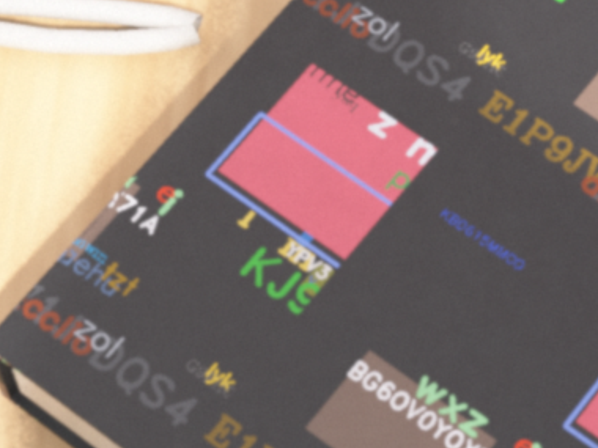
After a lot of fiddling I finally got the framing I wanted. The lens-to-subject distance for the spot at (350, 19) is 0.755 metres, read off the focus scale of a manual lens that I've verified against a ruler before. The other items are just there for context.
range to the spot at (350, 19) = 0.755 metres
